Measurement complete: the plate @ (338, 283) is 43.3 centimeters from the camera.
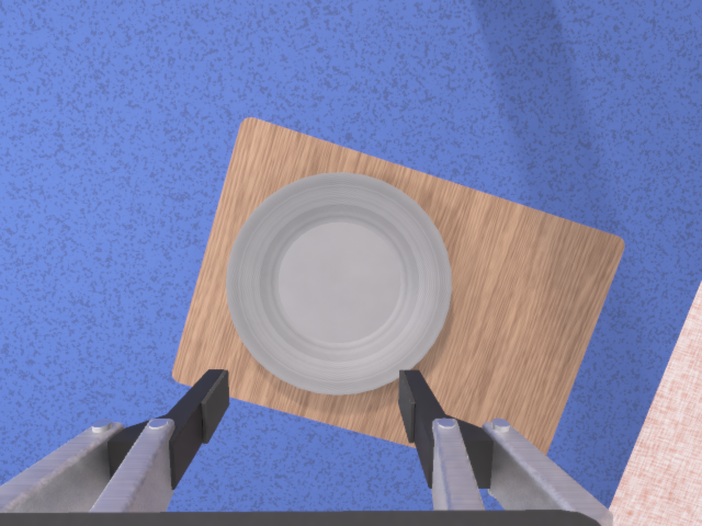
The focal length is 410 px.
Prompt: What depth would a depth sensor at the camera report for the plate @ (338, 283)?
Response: 43.3 centimeters

